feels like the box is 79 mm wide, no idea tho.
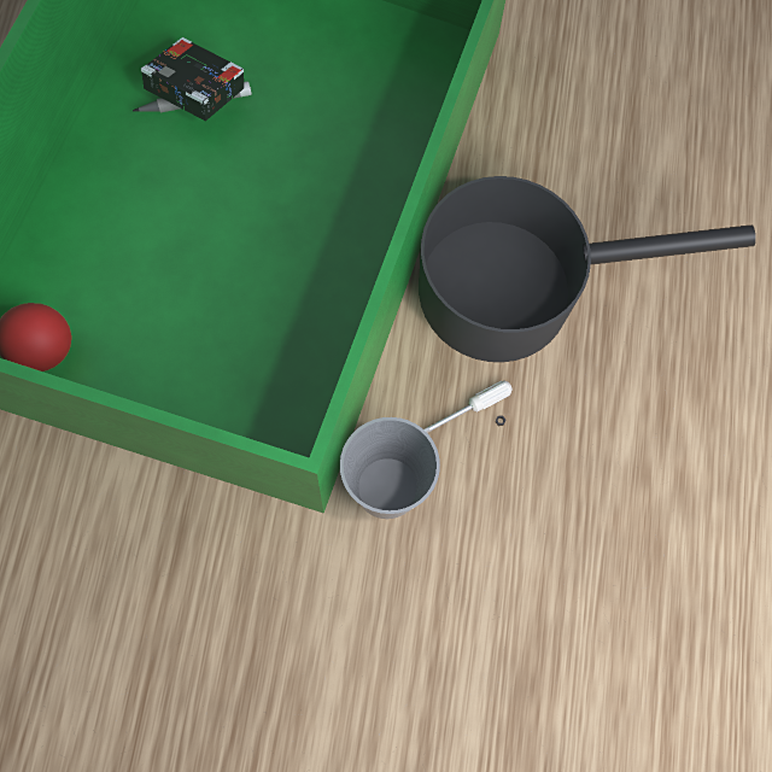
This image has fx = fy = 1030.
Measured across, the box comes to 88 mm.
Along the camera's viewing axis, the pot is 1117 mm out.
